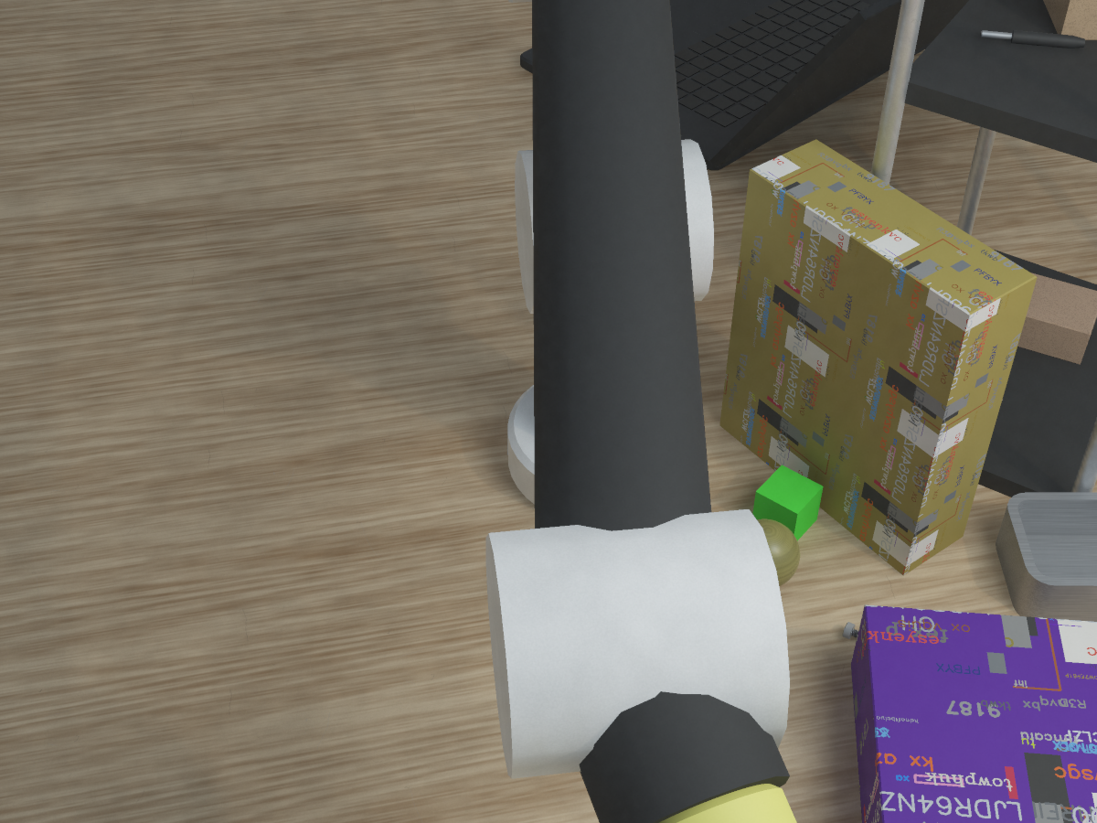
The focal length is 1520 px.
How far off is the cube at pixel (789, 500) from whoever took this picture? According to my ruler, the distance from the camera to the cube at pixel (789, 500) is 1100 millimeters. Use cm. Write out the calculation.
Depth = 110.0 cm (as stated)
Answer: 110.0 cm
